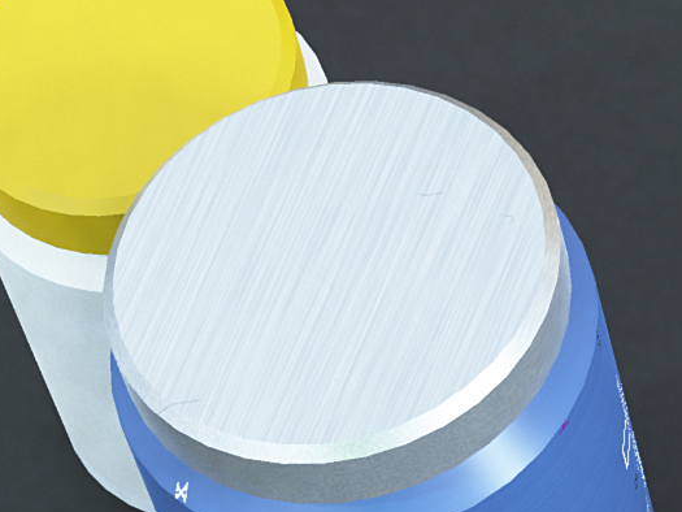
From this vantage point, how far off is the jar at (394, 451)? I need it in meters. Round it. 0.7 m
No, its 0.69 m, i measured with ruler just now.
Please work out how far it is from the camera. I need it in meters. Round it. 0.69 m
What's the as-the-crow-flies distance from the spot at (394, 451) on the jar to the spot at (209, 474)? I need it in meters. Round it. 0.03 m
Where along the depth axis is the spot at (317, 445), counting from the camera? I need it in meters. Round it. 0.69 m
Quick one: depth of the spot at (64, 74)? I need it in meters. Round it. 0.77 m
